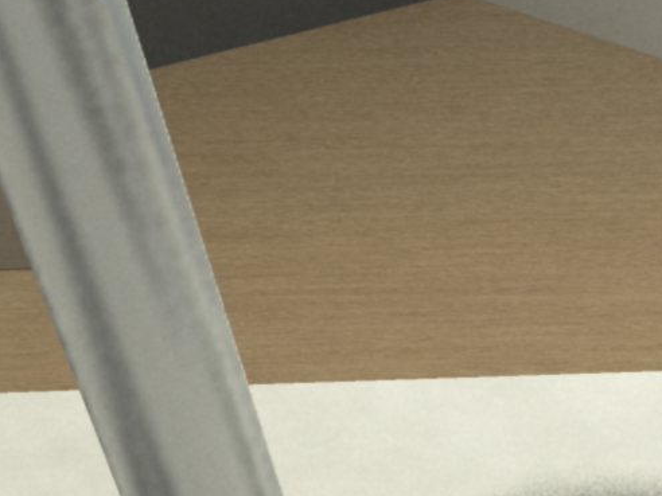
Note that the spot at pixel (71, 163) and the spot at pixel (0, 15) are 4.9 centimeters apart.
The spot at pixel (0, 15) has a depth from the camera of 56.5 centimeters.
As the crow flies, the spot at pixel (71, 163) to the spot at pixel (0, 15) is 4.9 centimeters.
